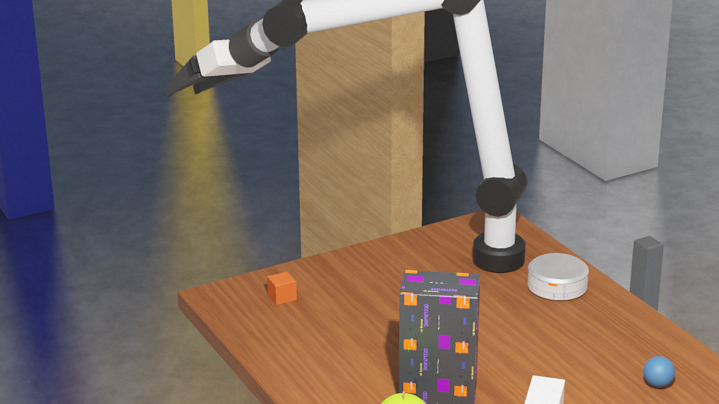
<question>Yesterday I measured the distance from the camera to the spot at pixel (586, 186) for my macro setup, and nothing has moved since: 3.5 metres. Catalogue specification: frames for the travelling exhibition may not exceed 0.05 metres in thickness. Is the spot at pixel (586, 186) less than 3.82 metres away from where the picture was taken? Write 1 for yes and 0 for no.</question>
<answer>1</answer>
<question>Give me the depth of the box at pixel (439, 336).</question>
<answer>Around 1.53 metres.</answer>
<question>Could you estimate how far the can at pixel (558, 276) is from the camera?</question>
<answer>Around 1.75 metres.</answer>
